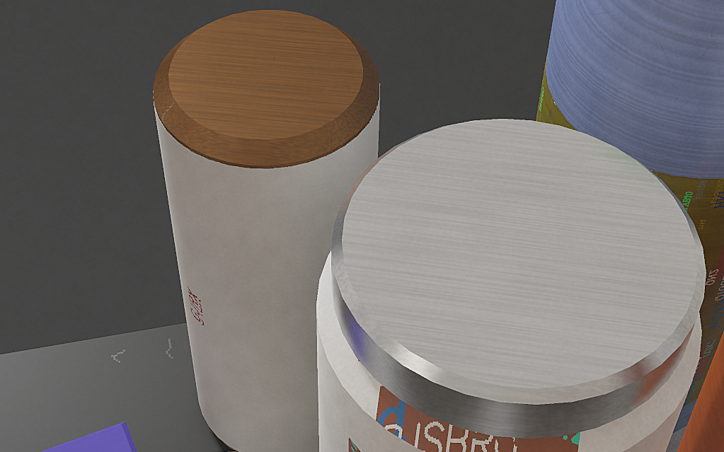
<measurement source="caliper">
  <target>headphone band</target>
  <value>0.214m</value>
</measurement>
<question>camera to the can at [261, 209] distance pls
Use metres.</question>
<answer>0.285m.</answer>
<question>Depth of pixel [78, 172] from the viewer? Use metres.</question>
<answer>That's 1.295m.</answer>
